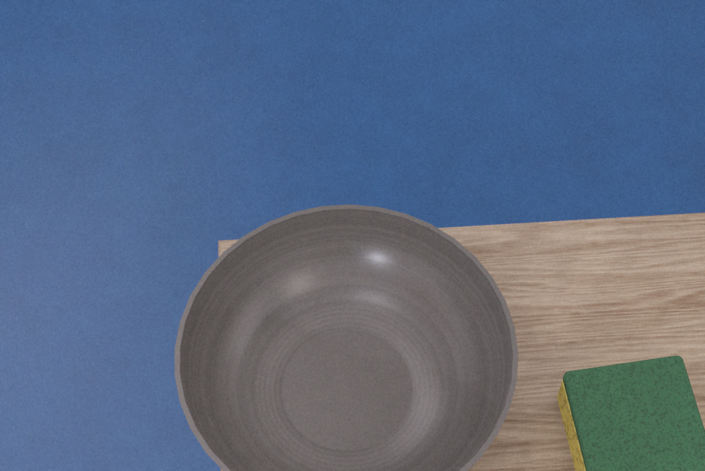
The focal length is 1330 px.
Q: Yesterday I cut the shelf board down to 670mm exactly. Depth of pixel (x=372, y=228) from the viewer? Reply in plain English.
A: It's 811mm away.
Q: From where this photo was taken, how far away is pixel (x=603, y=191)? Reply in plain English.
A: Depth: 1738mm.
